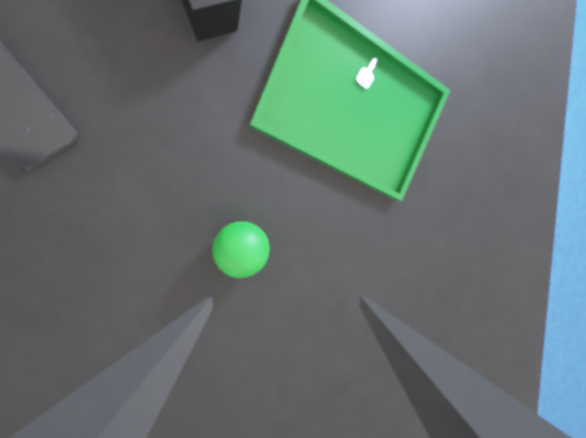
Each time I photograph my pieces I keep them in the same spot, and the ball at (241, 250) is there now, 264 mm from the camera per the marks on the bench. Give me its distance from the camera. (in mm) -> I'll go with the given 264 mm.
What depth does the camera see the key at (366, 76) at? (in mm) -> 337 mm from the camera.
